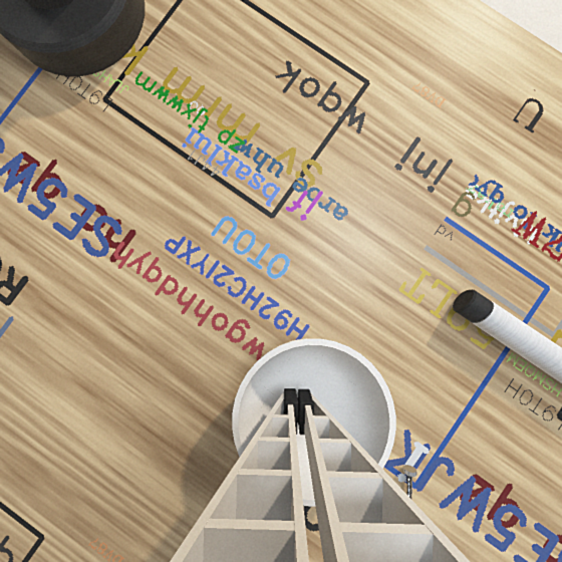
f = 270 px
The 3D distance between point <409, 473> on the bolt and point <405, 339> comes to 7.5 centimetres.
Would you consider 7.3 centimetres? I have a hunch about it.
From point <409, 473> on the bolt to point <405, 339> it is 7.5 centimetres.
